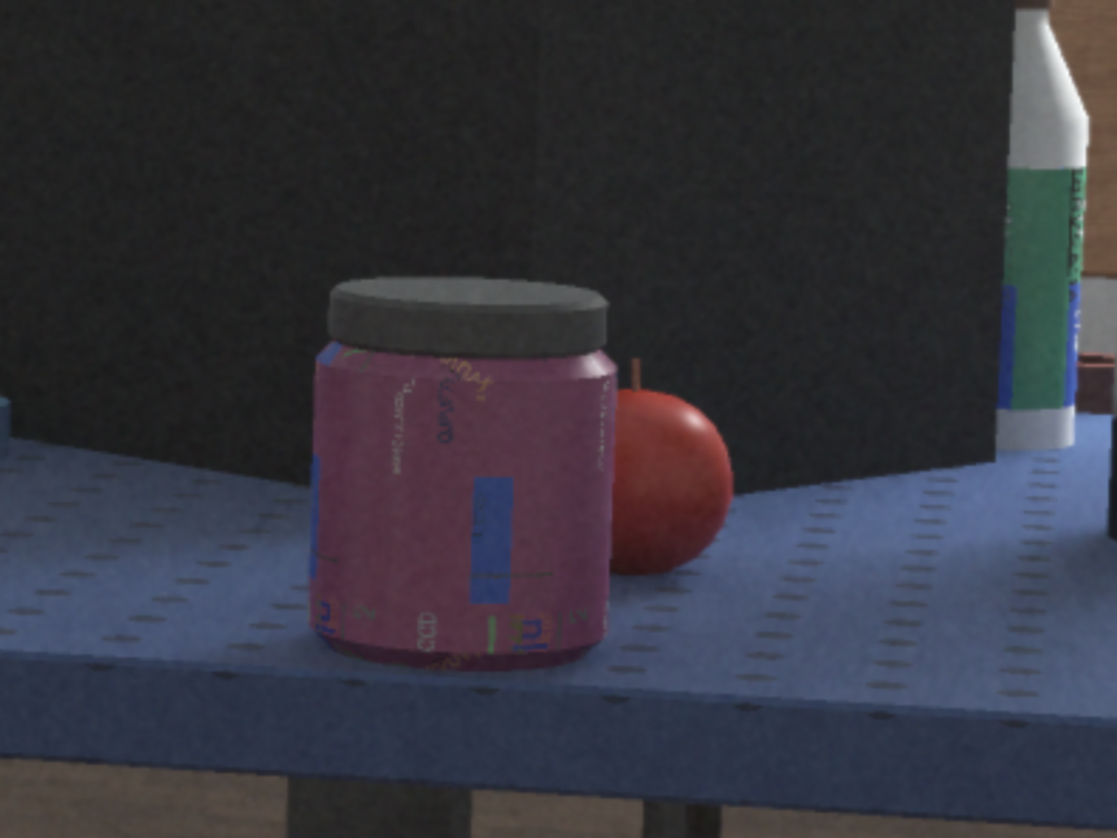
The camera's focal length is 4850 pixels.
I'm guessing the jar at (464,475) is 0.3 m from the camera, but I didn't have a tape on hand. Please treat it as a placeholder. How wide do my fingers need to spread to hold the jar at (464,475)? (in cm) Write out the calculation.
Depth ≈ 131.9 cm
Edge pixels: (314, 468), (610, 479)
Span in the image = √((610 - 314)² + (479 - 468)²) = 296 px
True span = depth · span in the image / focal length = 131.9 · 296 / 4850 = 8.0 cm
